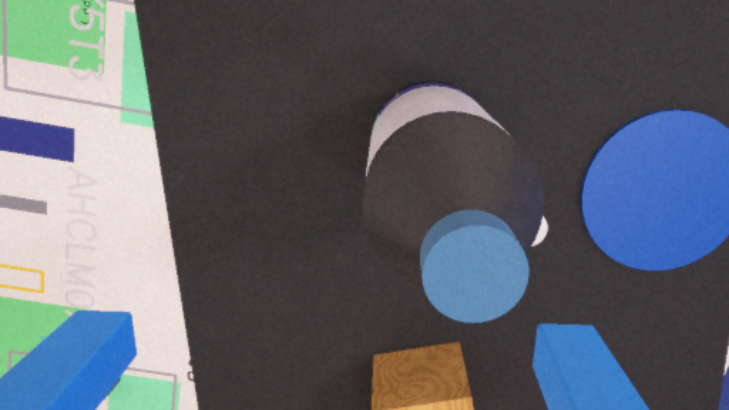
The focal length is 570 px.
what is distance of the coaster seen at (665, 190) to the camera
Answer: 13.1 inches.
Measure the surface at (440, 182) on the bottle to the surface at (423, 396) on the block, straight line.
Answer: 7.5 inches.
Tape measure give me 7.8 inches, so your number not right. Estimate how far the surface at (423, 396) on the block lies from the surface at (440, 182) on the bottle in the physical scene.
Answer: 7.8 inches.
